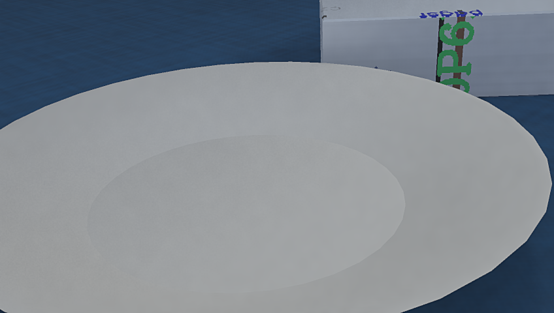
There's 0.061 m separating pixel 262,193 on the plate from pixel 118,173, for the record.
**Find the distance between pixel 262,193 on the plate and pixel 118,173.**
It comes to 0.061 m.

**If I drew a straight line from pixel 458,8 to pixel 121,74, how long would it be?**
I get 0.198 m.

